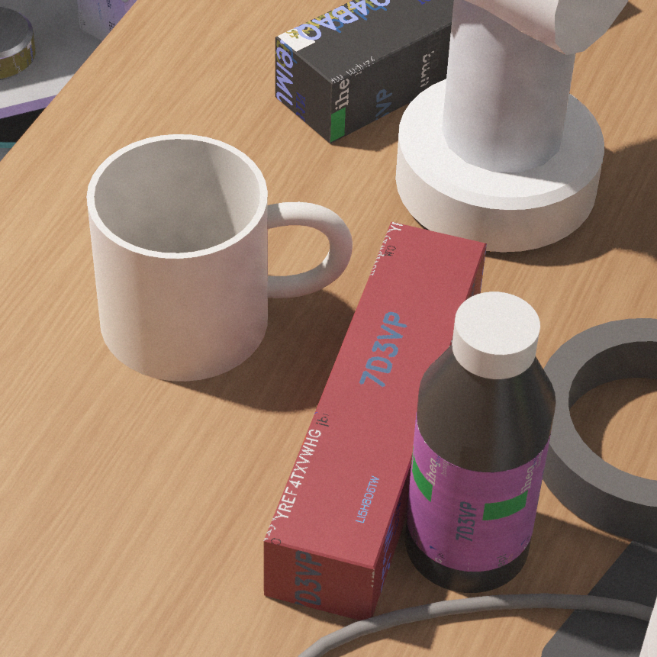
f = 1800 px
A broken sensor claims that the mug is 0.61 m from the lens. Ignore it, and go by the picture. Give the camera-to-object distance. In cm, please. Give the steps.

Real size ≈ 9.8 cm
Edges: (100, 326), (264, 180)
Size in pixels = √((264 - 100)² + (326 - 180)²) = 220 px
Depth = focal length · real size / size in pixels = 1800 · 9.8 / 220 = 80.2 cm
